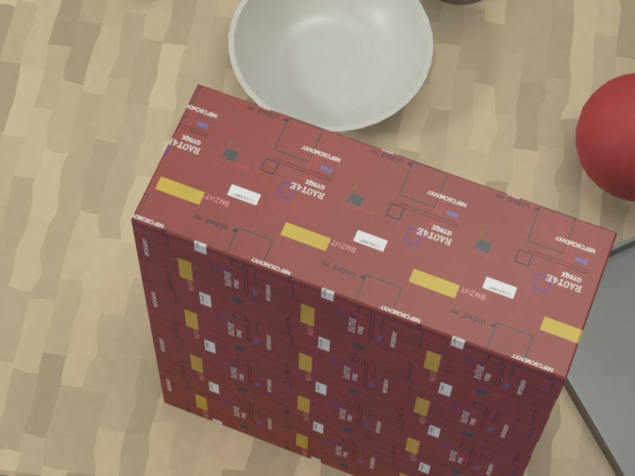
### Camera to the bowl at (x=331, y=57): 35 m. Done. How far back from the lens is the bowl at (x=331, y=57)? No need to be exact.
It looks closer to 35in, so I'd double-check that 35 m.

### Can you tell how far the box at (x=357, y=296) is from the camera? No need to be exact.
About 24in.

